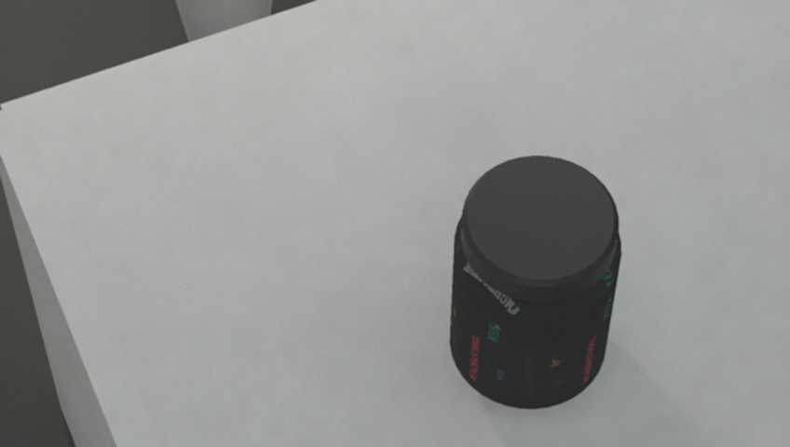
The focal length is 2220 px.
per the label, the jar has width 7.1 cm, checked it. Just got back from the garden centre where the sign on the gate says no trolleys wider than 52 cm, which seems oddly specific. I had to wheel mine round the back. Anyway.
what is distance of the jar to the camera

93.3 cm

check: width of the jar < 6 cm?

No

